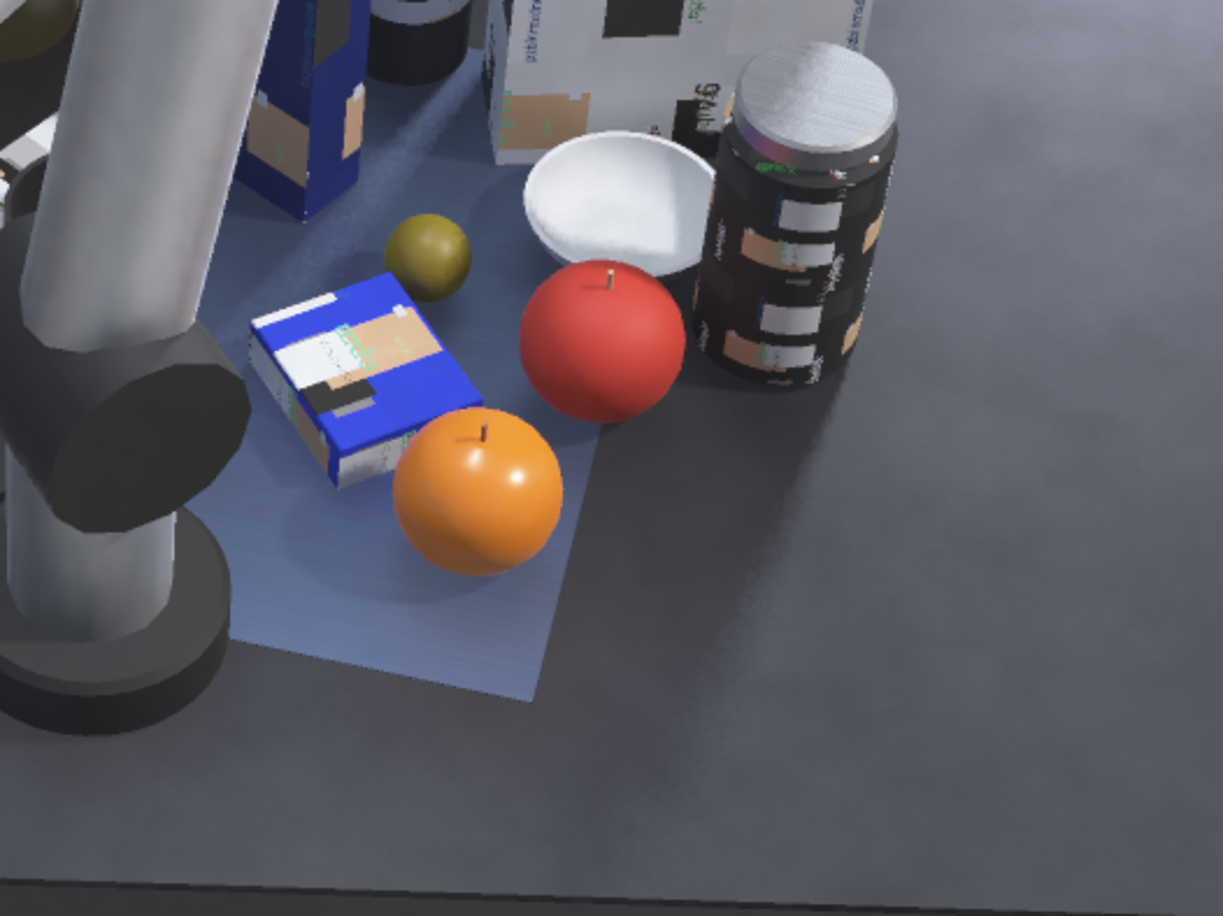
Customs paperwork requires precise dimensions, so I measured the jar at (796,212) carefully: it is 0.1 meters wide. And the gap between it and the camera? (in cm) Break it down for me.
Physical size = 10.0 cm (your figure)
Endpoints: (712, 197), (876, 229)
Size in the image = sqrt((876 - 712)^2 + (229 - 197)^2) = 167 px
Focal length: about 4190 px
Distance from the camera = focal length * physical size / size in the image = 4190 * 10.0 / 167 = 250.9 cm
